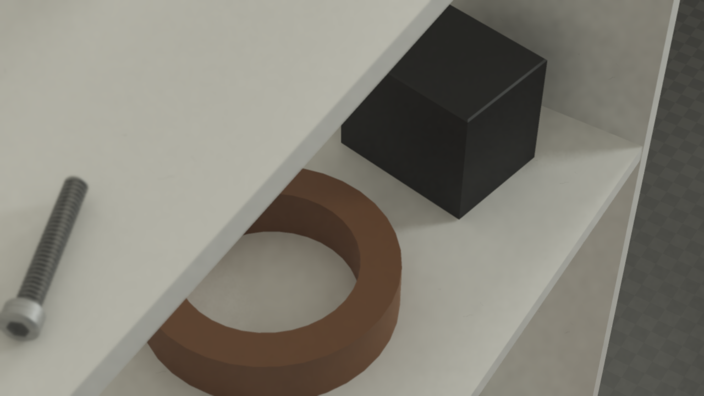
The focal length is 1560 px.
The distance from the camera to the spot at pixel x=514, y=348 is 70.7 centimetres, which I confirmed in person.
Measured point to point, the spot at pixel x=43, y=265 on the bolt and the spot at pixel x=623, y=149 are 34.8 centimetres apart.
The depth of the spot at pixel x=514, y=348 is 70.7 centimetres.
